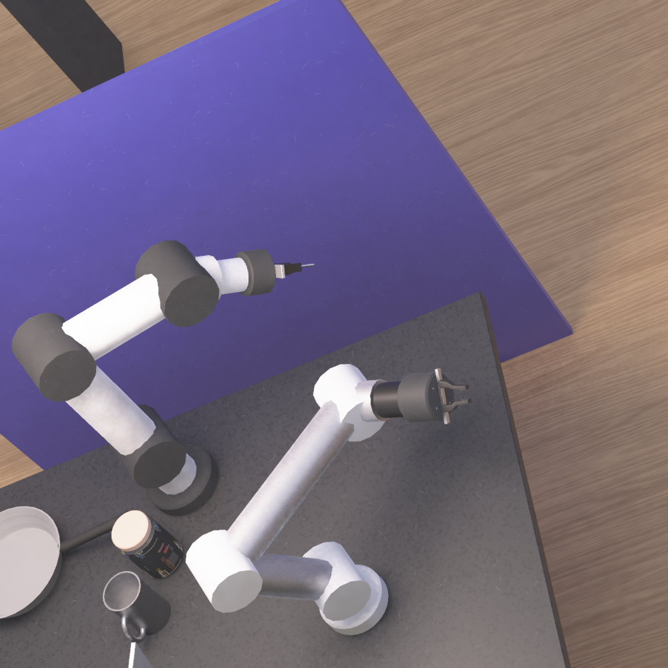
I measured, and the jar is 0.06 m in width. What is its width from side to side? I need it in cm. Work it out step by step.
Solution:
Actual span ≈ 6.0 cm (as stated)
No estimate is needed, so the answer is 6.0 cm.
